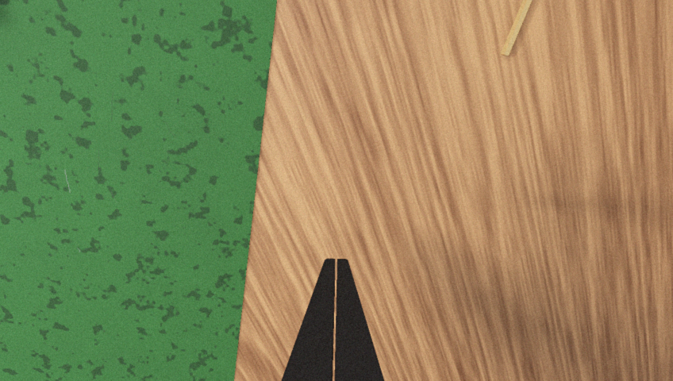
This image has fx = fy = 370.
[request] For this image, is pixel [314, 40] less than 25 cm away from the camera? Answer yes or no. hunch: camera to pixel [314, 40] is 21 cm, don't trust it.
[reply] yes
